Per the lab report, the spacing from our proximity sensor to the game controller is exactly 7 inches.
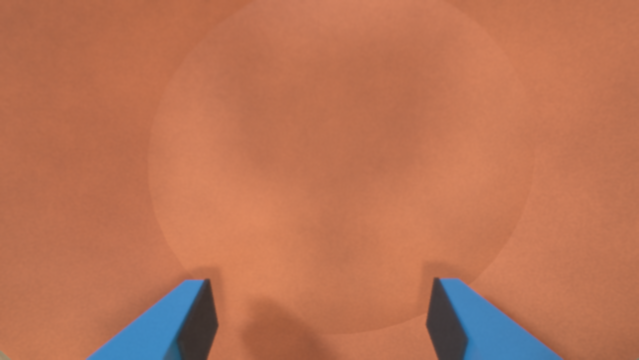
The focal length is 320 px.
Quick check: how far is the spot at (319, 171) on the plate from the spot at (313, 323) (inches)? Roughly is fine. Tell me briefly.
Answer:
It's about 2 inches.
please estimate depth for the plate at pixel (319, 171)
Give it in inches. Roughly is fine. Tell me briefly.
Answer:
Maybe 3 inches.
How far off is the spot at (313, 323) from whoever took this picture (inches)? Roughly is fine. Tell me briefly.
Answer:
Estimated at 4 inches.
